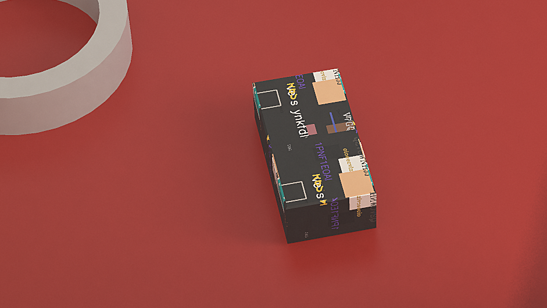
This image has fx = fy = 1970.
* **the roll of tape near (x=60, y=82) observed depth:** 0.869m
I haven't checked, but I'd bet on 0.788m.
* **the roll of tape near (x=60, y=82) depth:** 0.869m
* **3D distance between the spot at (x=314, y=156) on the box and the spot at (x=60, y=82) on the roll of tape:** 0.121m
